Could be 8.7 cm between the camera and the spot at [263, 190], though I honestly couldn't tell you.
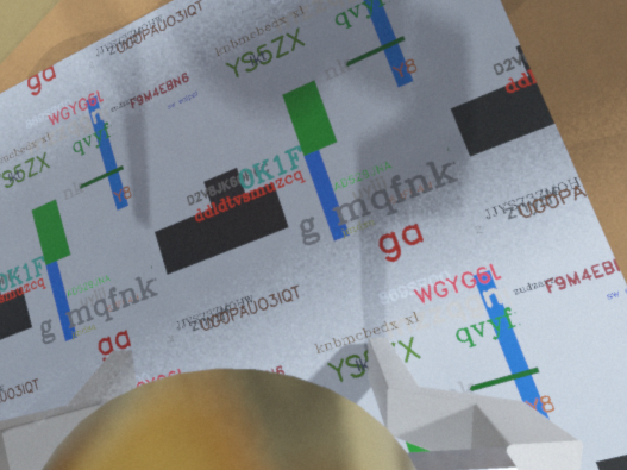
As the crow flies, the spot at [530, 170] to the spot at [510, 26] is 4 cm.
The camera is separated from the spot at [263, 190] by 14.7 cm.
